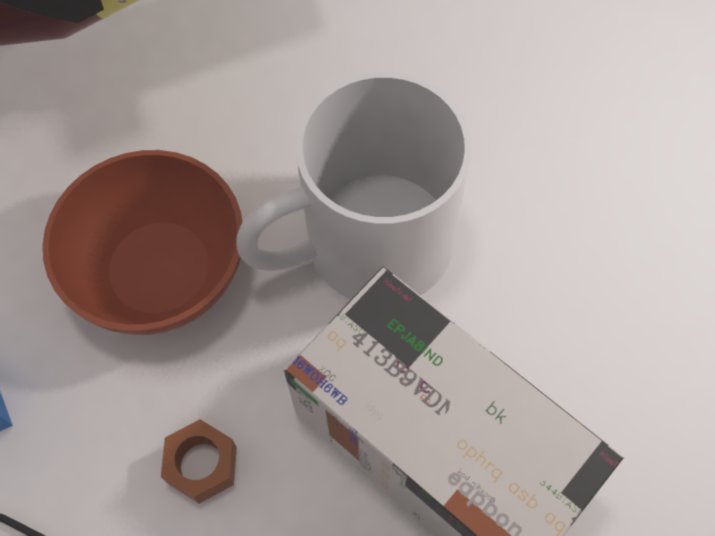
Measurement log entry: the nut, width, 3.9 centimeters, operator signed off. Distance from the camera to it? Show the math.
Actual size = 3.9 cm (given)
Endpoints: (165, 439), (233, 482)
Size in pixels = √((233 - 165)² + (482 - 439)²) = 80 px
Focal length ≈ 950 px
Distance from the camera = focal length · actual size / size in pixels = 950 · 3.9 / 80 = 46.3 cm
